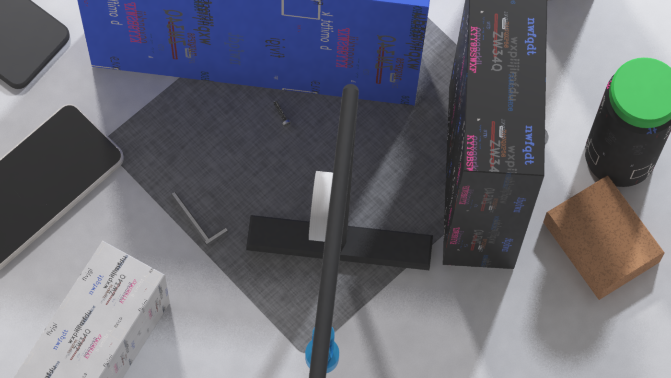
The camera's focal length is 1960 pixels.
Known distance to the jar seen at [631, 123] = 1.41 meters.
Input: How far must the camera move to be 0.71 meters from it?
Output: That comes to 0.7 meters.
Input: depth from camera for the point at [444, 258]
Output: The camera is 1.48 meters from the point at [444, 258].
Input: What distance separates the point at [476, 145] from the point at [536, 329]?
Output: It comes to 0.21 meters.
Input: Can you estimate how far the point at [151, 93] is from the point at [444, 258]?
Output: 0.27 meters
